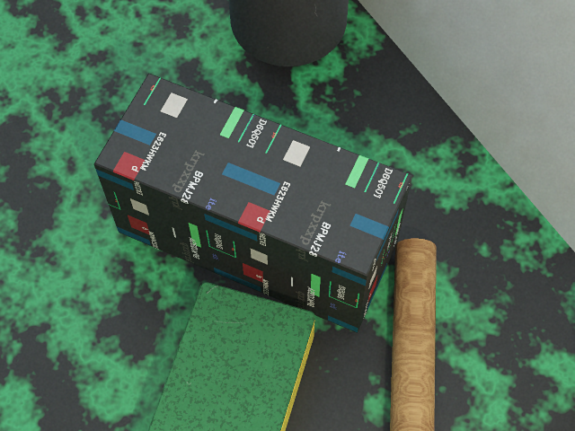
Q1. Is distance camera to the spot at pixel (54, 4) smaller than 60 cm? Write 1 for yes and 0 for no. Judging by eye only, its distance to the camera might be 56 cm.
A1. 0

